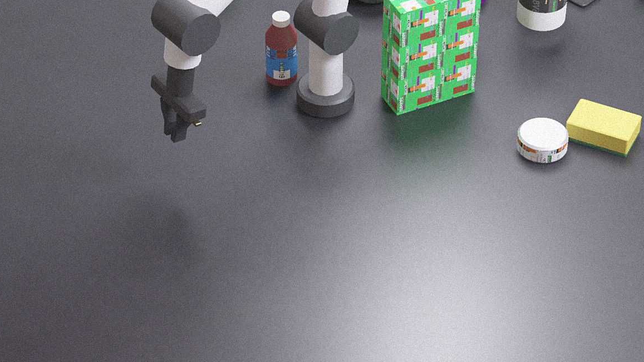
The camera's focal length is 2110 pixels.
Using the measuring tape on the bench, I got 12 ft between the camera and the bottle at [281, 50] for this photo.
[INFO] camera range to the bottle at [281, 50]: 12 ft
